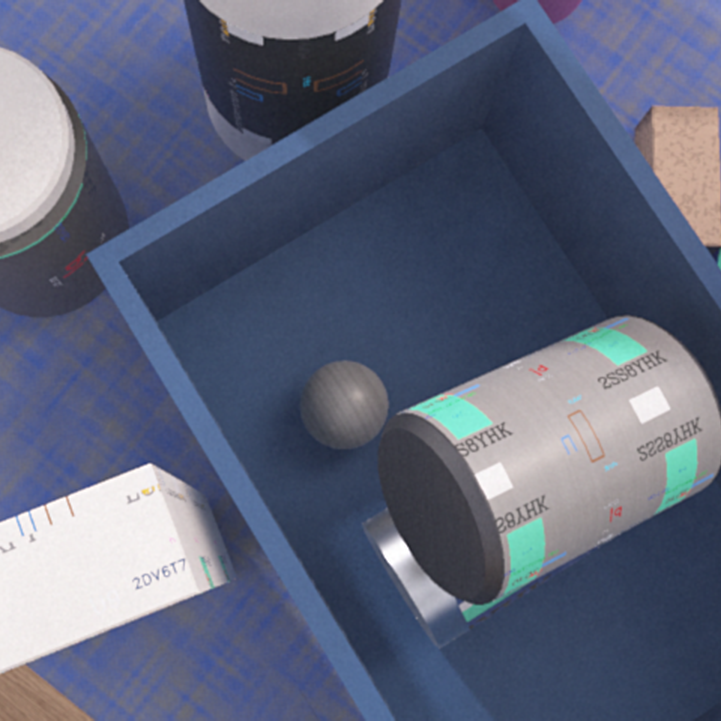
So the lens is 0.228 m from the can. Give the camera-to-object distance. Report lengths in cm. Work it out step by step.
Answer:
Distance from the camera ≈ 22.8 cm (as stated)
No estimate is needed, so the answer is 22.8 cm.
